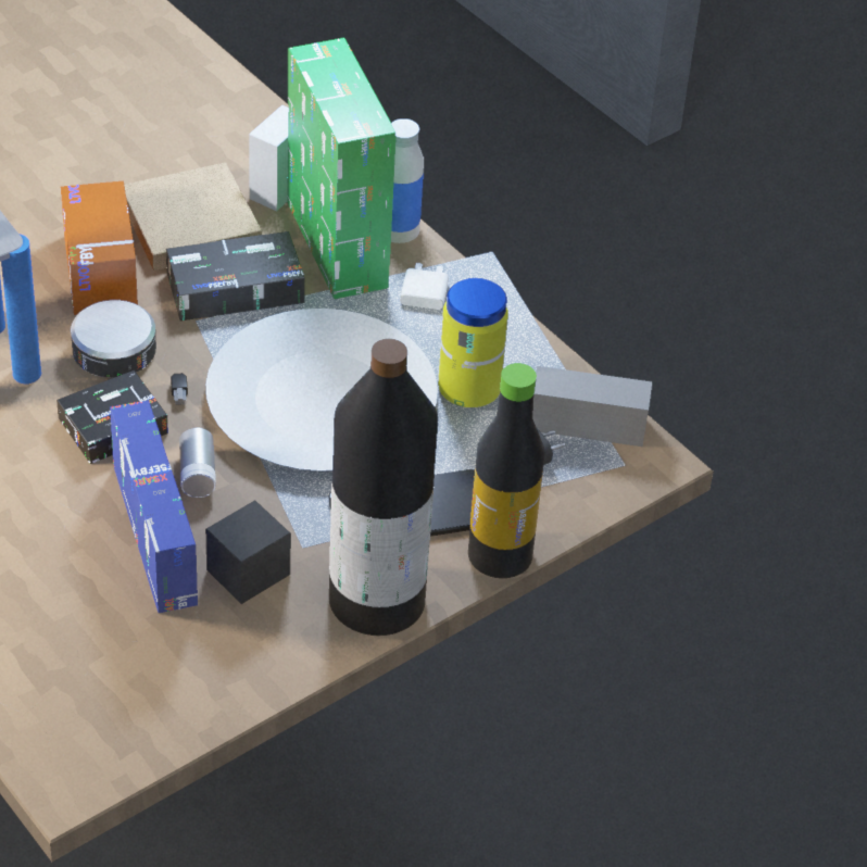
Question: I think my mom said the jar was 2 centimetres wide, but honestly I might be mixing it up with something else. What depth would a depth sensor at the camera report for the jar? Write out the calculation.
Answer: Actual size ≈ 6.0 cm
Edge pixels: (442, 340), (504, 345)
Size in the image = √((504 − 442)² + (345 − 340)²) = 62 px
Focal length ≈ 2360 px
Depth = focal length × actual size / size in the image = 2360 × 6.0 / 62 = 228.4 cm
